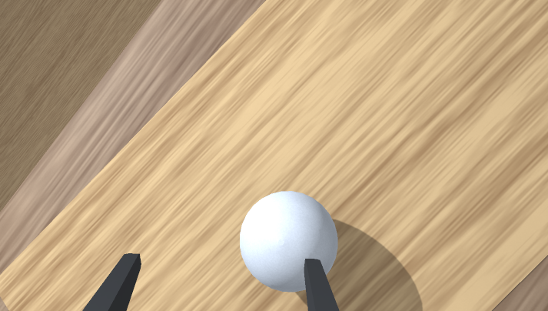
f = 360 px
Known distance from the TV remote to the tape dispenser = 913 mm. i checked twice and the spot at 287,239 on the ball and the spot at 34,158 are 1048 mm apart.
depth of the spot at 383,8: 186 mm
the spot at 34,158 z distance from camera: 953 mm
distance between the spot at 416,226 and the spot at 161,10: 179 mm
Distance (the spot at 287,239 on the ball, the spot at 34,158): 1048 mm
